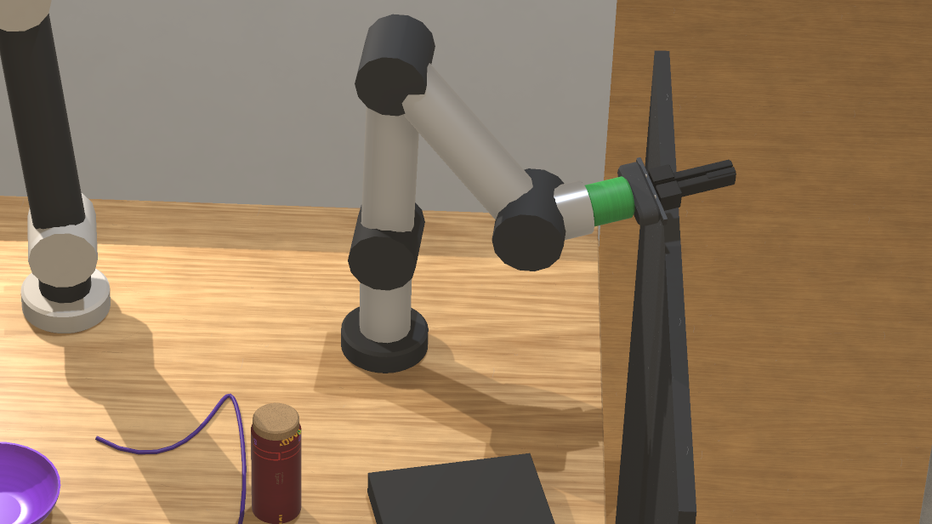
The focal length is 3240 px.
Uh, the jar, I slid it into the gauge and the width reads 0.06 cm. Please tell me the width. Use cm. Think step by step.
0.06 cm can't be right, so I'll go by the picture.
Distance ≈ 394.3 cm
Edge pixels: (251, 463), (300, 463)
Apparent size = 300 - 251 = 49 px
Physical size = distance · apparent size / focal length = 394.3 · 49 / 3240 = 6.0 cm
